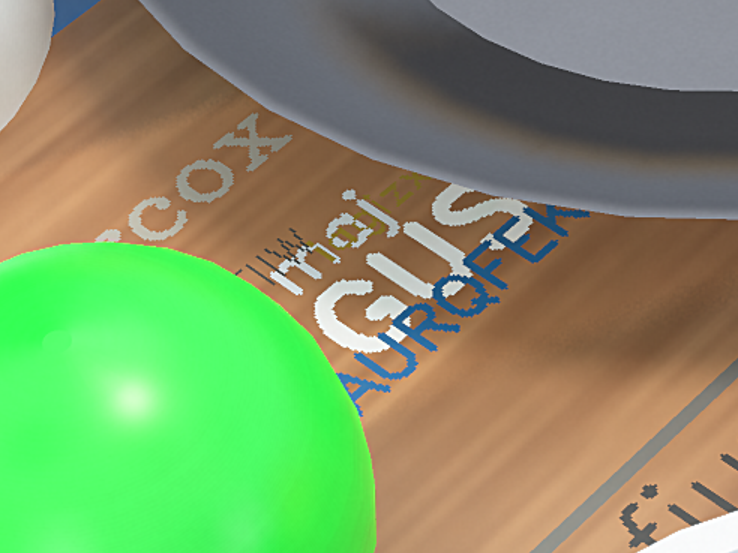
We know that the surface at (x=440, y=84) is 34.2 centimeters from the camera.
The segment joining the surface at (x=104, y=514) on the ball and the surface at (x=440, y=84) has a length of 10.7 centimeters.
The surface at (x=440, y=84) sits 34.2 centimeters from the camera.
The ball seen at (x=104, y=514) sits 25.2 centimeters from the camera.
